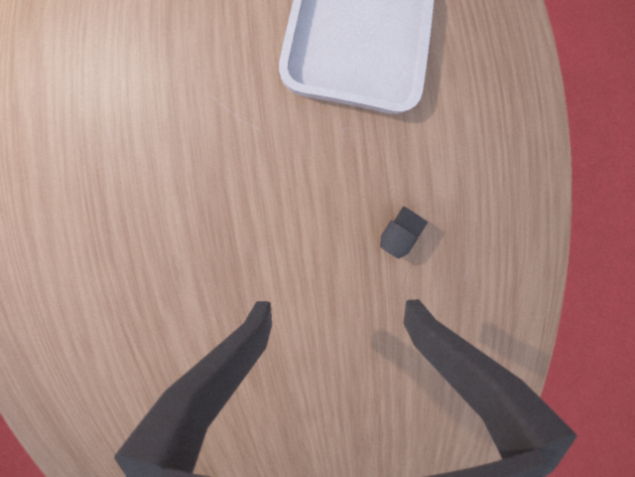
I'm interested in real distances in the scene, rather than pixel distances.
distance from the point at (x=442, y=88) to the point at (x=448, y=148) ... 41 millimetres
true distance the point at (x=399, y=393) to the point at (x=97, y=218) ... 275 millimetres
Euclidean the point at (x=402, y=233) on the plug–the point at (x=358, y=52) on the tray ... 118 millimetres
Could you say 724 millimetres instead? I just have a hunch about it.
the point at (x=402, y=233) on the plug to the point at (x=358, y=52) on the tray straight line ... 118 millimetres
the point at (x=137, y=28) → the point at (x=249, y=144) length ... 127 millimetres
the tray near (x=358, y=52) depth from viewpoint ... 178 millimetres
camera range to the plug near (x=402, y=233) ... 190 millimetres
